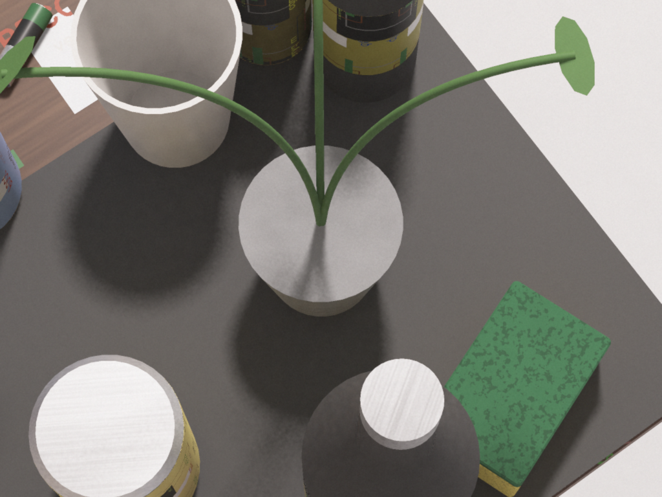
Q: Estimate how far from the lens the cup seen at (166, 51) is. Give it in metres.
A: 0.924 metres.
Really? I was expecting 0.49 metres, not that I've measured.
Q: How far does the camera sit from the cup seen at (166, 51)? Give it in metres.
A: 0.924 metres.
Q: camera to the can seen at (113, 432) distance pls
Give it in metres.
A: 0.775 metres.
